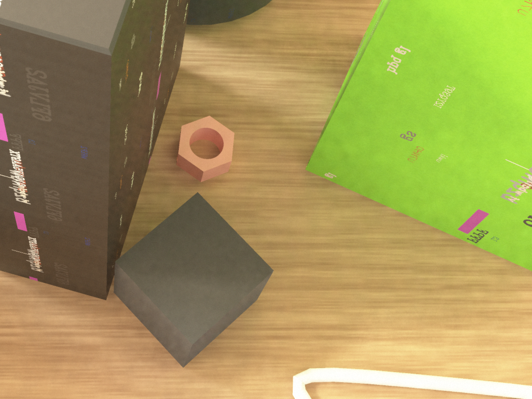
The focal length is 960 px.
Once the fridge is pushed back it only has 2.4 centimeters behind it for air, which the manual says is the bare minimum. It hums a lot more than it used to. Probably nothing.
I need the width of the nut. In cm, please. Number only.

1.9

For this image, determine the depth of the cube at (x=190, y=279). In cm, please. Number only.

30

